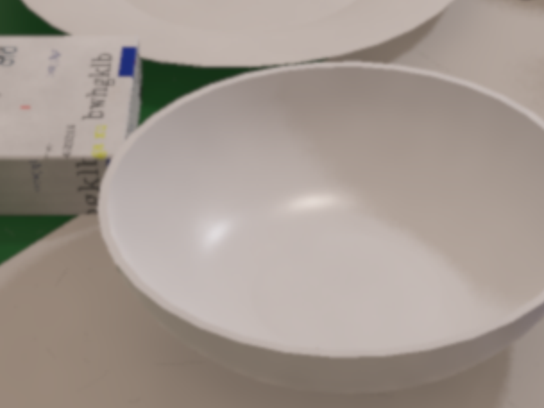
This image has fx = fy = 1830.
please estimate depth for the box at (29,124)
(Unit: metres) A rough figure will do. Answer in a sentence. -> The range from the camera to the box at (29,124) is 0.67 meters.
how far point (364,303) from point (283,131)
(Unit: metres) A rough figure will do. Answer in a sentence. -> The direct distance between point (364,303) and point (283,131) works out to 0.08 meters.
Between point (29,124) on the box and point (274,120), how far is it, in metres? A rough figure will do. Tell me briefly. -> Straight-line distance, point (29,124) on the box to point (274,120): 0.09 meters.
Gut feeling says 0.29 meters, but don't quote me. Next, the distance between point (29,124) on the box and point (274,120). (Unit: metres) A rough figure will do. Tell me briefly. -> Straight-line distance, point (29,124) on the box to point (274,120): 0.09 meters.
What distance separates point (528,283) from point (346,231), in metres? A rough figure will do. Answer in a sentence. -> Between point (528,283) and point (346,231), the distance is 0.08 meters.
